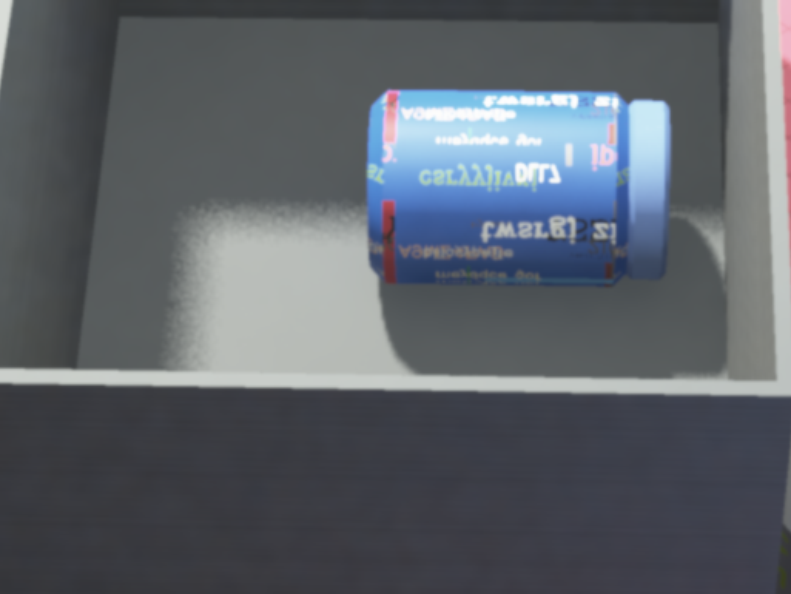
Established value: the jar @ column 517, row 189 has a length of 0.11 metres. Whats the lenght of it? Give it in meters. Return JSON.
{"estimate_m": 0.11}
